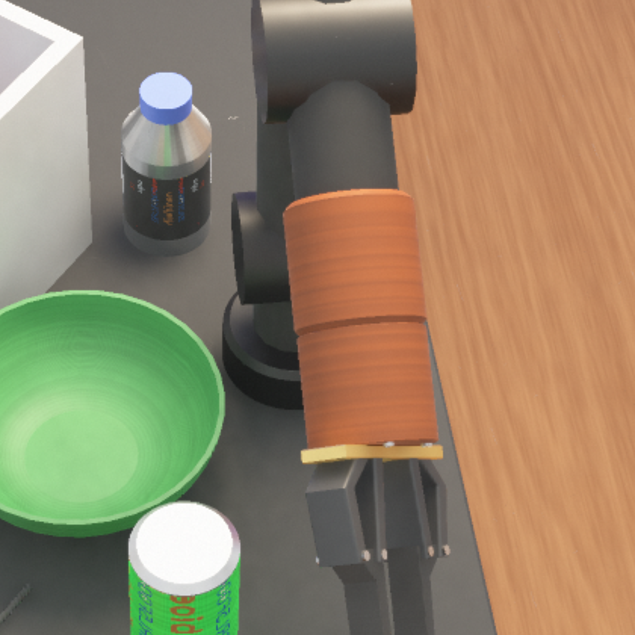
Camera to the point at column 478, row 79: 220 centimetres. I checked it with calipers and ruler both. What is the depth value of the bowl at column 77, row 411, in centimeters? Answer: Around 114.1 centimetres
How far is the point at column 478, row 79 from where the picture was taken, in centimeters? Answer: 220 centimetres
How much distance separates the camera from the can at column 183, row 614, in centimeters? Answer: Around 95.3 centimetres
